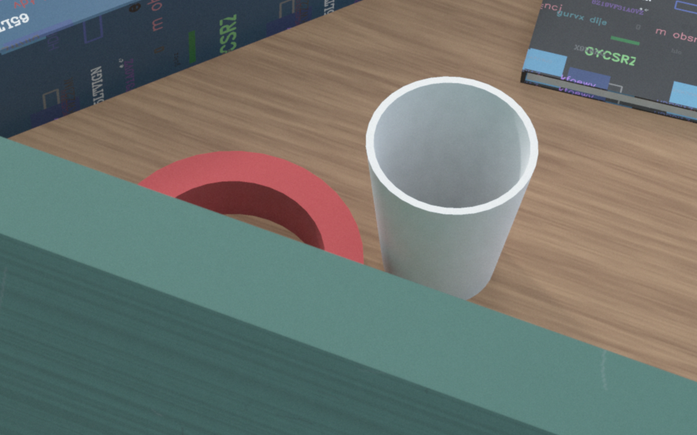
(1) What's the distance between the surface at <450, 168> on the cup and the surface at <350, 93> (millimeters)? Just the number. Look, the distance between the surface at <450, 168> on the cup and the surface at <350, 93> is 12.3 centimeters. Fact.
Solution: 123
